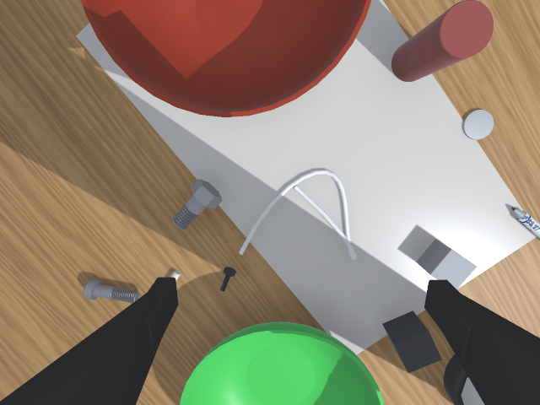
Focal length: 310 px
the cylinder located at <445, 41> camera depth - 7.3 inches.
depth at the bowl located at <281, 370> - 12.6 inches.
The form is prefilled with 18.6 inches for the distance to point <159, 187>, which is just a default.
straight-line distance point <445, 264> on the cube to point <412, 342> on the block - 3 inches.
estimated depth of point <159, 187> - 11.4 inches.
